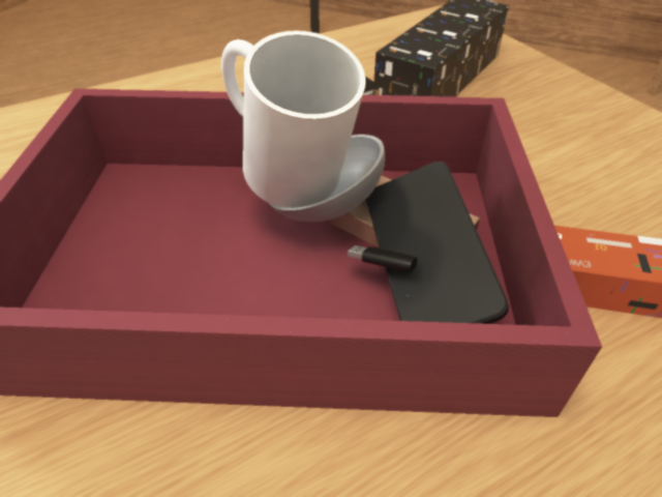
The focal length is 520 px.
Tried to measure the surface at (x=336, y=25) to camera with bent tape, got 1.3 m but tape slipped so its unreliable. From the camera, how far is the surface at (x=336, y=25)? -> Along the camera's viewing axis, the surface at (x=336, y=25) is 3.159 m out.
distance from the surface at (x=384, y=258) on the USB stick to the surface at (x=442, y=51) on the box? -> The vector from the surface at (x=384, y=258) on the USB stick to the surface at (x=442, y=51) on the box has a length of 0.288 m.
